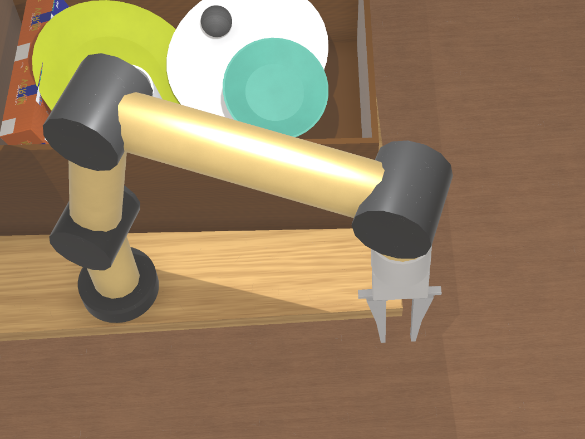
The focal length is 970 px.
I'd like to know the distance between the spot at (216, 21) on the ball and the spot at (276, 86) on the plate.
151 mm
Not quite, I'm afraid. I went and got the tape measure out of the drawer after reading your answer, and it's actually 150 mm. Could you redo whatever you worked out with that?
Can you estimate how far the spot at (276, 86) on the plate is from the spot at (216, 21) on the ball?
150 mm
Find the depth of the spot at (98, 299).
1411 mm
